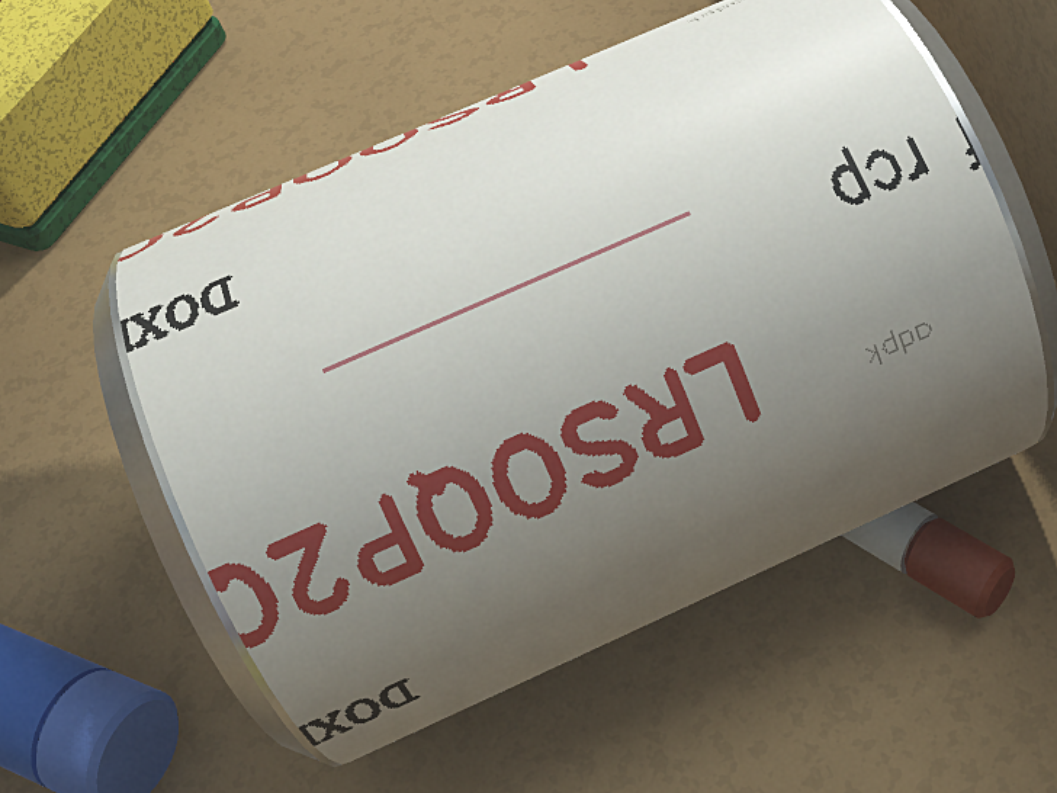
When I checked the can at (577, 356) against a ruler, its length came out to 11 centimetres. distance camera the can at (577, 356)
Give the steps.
Actual size ≈ 11.0 cm, as given
Endpoints: (152, 541), (1016, 175)
Size in pixels = √((1016 − 152)² + (541 − 175)²) = 938 px
Focal length ≈ 1590 px
Distance from the camera = focal length × actual size ÷ size in pixels = 1590 × 11.0 ÷ 938 = 18.6 cm
